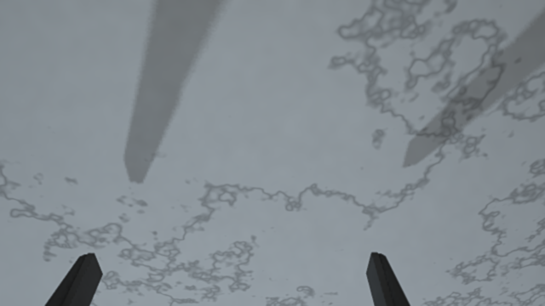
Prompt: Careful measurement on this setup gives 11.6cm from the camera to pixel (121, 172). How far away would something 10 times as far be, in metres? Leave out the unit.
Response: 1.16

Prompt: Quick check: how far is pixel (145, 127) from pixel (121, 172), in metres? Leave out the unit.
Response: 0.019

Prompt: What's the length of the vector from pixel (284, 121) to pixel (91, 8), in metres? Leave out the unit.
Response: 0.057

